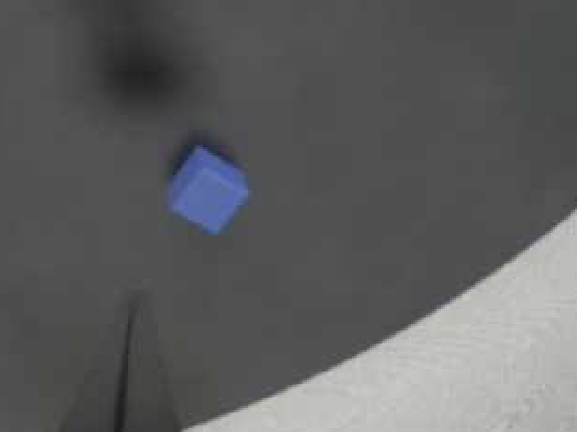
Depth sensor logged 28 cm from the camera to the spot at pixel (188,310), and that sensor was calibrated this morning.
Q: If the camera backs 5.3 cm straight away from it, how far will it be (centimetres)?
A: 33.3 cm
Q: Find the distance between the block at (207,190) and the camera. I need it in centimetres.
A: Around 20.7 cm
